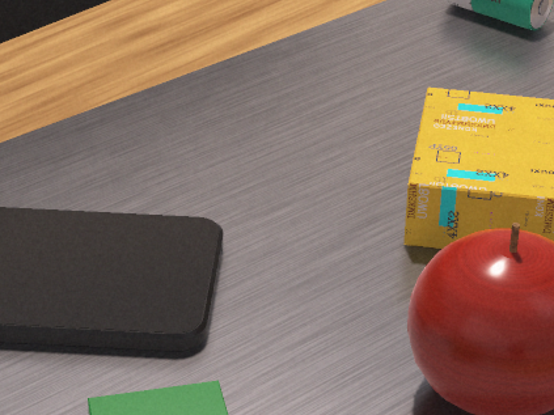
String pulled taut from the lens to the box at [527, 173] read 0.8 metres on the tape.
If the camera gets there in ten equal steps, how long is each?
0.08 metres.

